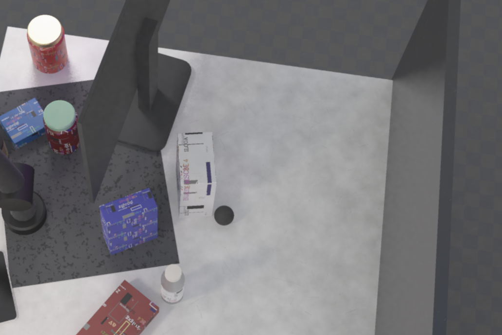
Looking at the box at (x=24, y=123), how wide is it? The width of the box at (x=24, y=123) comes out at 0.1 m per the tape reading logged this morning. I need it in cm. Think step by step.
True size ≈ 10.0 cm, as given
Answer: 10.0 cm
